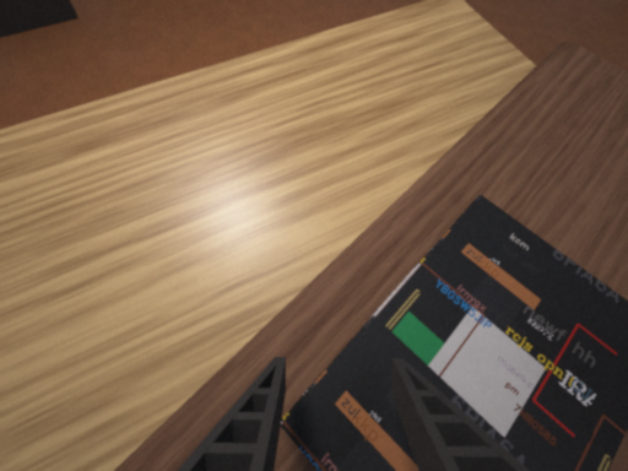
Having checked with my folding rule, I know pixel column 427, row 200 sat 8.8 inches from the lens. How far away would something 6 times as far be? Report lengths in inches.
52.8 inches
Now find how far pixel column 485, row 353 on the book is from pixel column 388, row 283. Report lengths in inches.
About 2.6 inches
